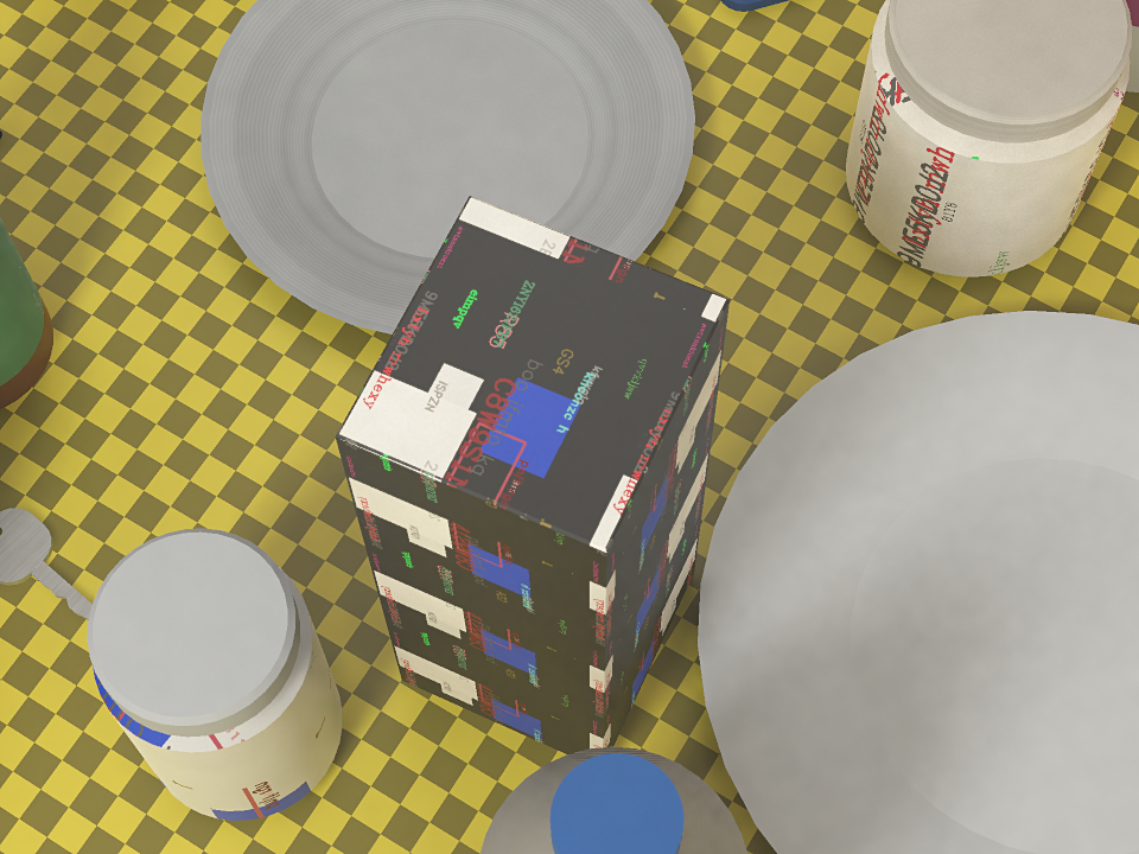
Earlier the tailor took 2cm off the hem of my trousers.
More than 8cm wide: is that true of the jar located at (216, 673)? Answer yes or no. No
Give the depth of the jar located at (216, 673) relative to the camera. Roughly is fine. Its depth is about 59cm.
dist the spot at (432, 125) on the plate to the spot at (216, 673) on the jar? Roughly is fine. approx 27cm
